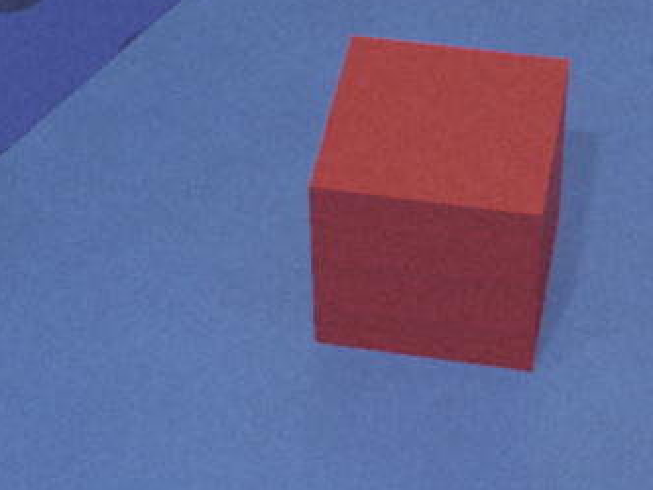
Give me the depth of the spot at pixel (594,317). 13 in.
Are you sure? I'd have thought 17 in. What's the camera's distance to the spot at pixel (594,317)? 13 in.
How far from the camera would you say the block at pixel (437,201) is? 12 in.
